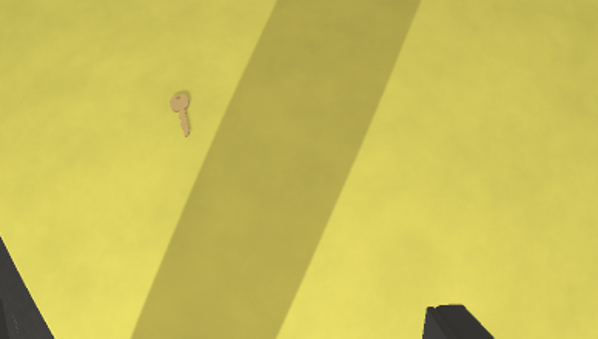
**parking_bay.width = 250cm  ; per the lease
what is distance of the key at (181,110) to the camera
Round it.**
That's 49cm.

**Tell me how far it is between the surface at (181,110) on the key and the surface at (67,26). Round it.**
Around 20cm, point to point.

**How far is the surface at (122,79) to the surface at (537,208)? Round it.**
43cm or so.

